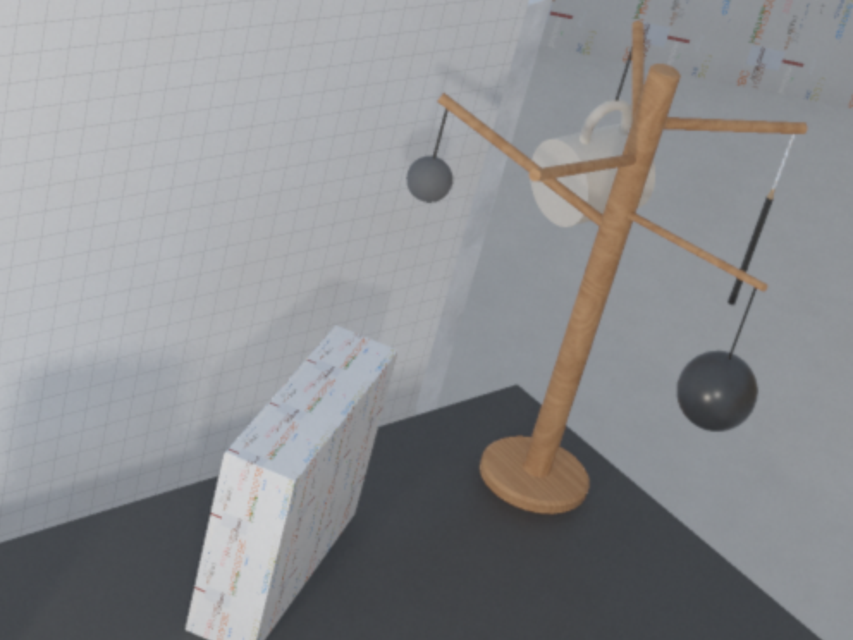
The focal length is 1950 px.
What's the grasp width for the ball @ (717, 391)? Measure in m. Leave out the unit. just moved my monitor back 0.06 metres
0.06

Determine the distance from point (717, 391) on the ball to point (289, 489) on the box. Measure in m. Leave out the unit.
0.36

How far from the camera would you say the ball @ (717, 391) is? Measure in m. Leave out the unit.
1.55

